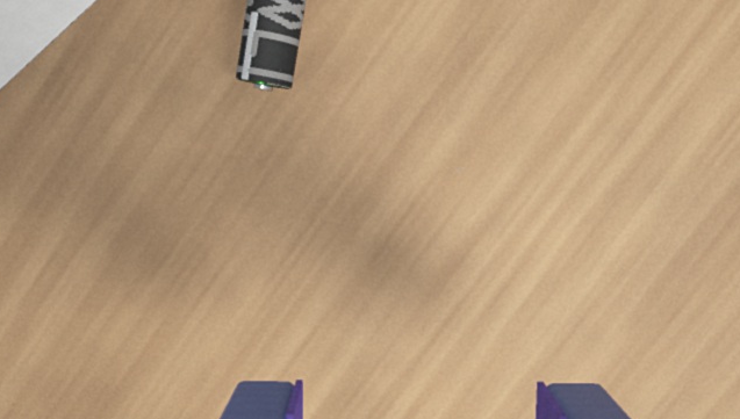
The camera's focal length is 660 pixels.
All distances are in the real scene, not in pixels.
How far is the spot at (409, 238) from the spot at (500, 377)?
approx 0.047 metres
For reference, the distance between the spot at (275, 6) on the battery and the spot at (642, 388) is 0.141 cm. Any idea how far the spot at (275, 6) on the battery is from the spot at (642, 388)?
It looks closer to 0.141 metres, so I'd double-check that 0.141 cm.
